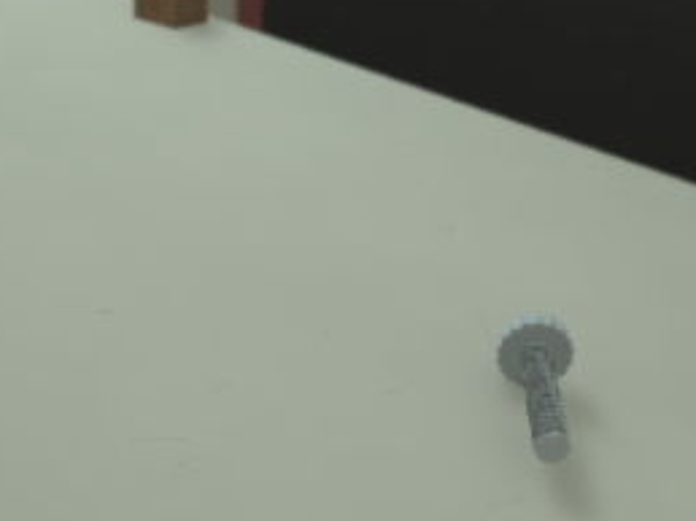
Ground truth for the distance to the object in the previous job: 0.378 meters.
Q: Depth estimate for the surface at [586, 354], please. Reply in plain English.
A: About 0.269 meters from the camera.
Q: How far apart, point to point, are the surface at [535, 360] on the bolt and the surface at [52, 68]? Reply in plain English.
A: My estimate is 0.331 meters.
